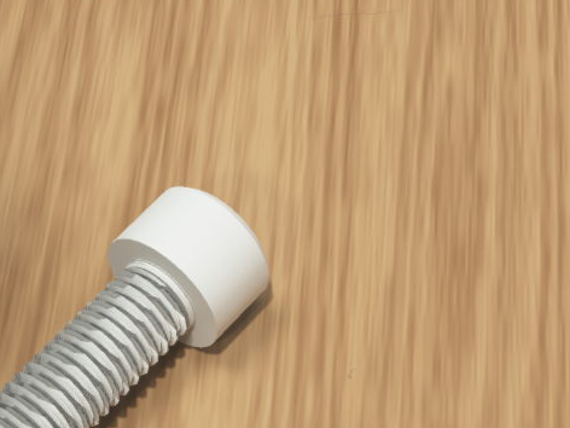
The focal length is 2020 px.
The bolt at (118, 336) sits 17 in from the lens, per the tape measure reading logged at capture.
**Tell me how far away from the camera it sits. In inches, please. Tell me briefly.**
According to the information above, 17 in.

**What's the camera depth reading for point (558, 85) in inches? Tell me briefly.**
20 in from the camera.

